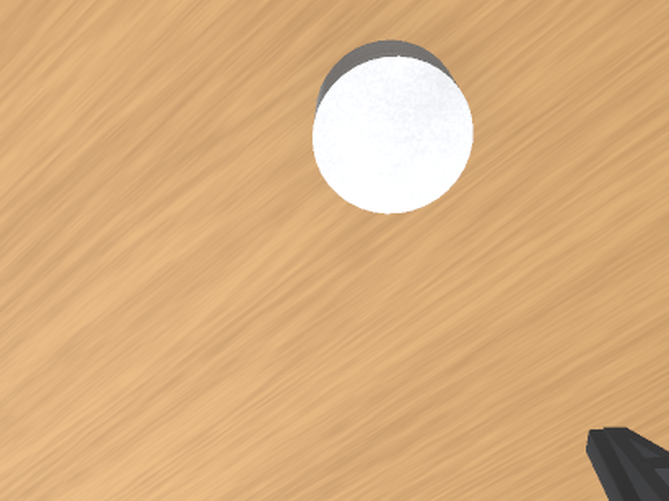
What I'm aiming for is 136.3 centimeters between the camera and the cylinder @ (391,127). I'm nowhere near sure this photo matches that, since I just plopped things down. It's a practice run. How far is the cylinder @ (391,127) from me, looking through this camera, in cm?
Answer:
16.8 centimeters
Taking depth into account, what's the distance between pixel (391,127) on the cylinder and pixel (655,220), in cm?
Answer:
8.3 centimeters
